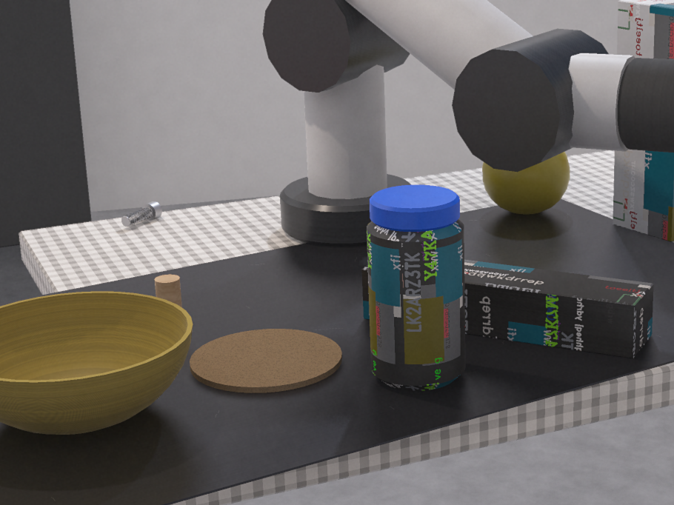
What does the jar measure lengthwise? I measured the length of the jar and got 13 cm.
13 cm
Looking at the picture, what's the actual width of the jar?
6 cm
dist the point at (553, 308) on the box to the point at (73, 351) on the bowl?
32 cm
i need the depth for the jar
88.1 cm
